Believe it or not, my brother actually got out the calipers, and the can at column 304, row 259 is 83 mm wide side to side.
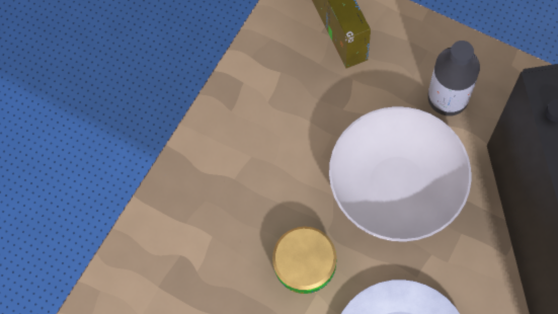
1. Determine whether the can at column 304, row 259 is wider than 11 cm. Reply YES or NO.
NO.
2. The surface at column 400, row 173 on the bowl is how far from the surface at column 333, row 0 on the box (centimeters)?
26.3 cm.
